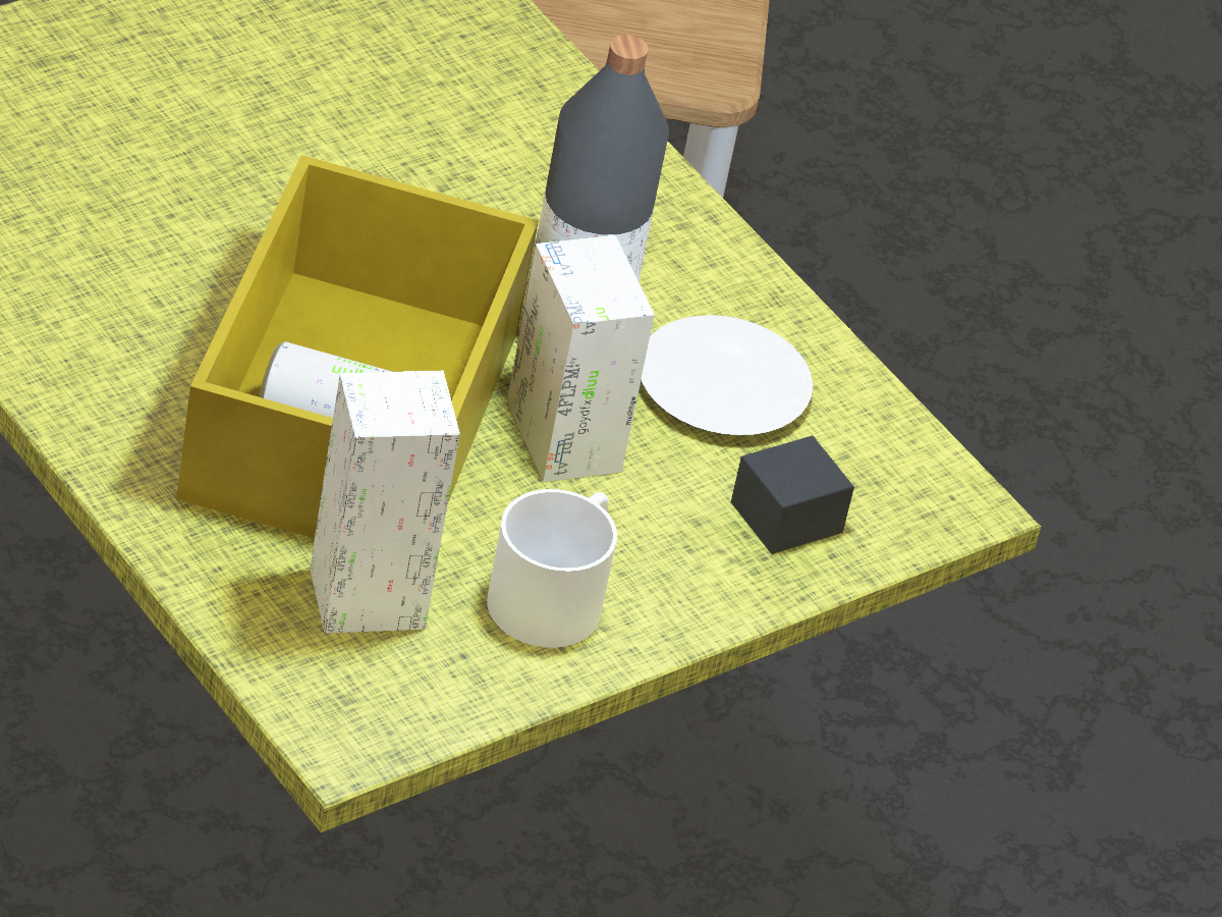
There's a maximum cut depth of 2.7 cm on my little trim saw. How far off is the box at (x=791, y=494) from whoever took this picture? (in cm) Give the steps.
True size ≈ 9.2 cm
Endpoints: (737, 510), (846, 478)
Size in the image = √((846 - 737)² + (510 - 478)²) = 114 px
Focal length ≈ 4940 px
Distance = focal length × true size / size in the image = 4940 × 9.2 / 114 = 398.7 cm
